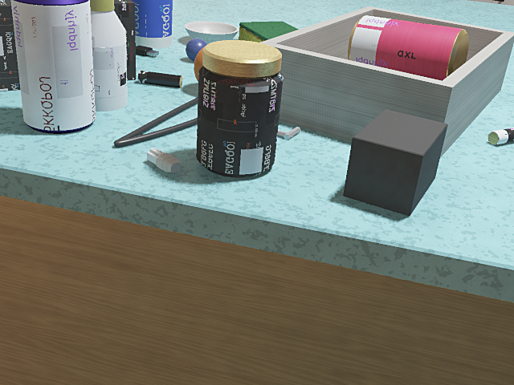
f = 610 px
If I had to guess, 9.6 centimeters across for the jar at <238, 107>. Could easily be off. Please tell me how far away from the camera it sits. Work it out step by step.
Real span ≈ 6.7 cm
Endpoints: (197, 107), (279, 110)
Span in the image = sqrt((279 - 197)^2 + (110 - 107)^2) = 82 px
Distance from the camera = focal length * real span / span in the image = 610 * 6.7 / 82 = 49.8 cm
